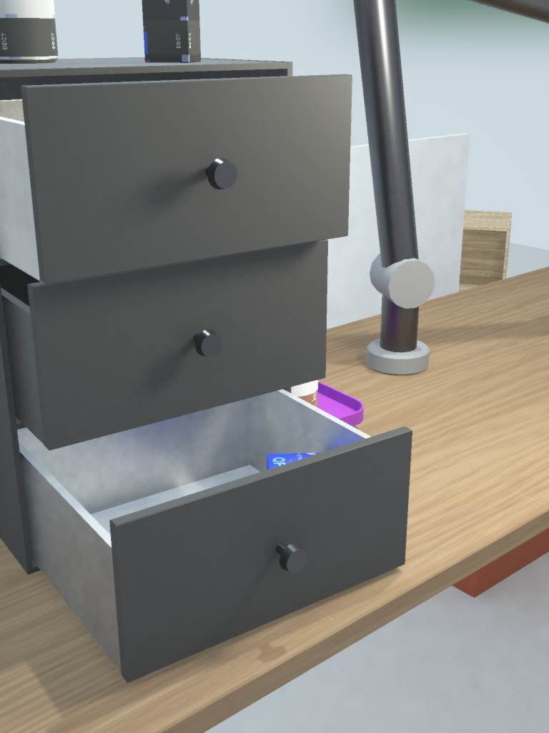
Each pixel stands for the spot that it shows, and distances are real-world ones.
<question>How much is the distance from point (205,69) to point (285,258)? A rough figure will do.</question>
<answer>Around 21 centimetres, point to point.</answer>
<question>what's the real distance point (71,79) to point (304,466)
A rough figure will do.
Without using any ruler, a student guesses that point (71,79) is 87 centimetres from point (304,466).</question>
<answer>That's roughly 60 centimetres.</answer>
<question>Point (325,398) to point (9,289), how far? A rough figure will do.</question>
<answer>Just about 54 centimetres.</answer>
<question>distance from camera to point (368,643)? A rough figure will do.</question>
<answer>Somewhere near 212 centimetres.</answer>
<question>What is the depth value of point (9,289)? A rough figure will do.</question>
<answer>About 107 centimetres.</answer>
